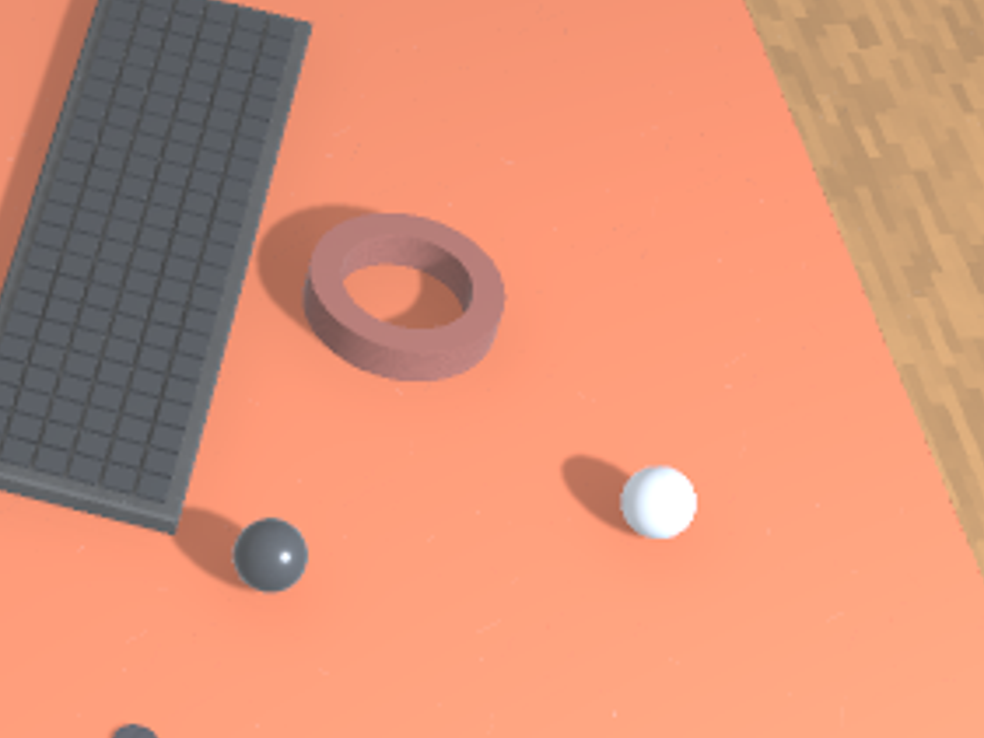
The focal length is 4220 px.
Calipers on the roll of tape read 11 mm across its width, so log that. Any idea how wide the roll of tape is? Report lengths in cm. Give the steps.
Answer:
11 mm can't be right, so I'll go by the picture.
Depth ≈ 239.3 cm
Opposite edges: (309, 266), (495, 328)
Span in the image = sqrt((495 - 309)^2 + (328 - 266)^2) = 196 px
Real span = depth * span in the image / focal length = 239.3 * 196 / 4220 = 11.1 cm
